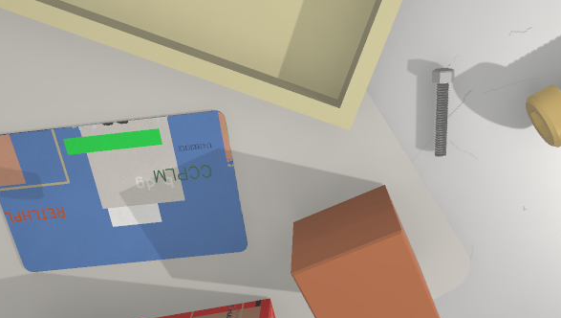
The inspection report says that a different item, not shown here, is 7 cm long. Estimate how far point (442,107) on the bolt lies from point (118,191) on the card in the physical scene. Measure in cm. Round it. 12
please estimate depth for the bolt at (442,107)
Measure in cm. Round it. 16
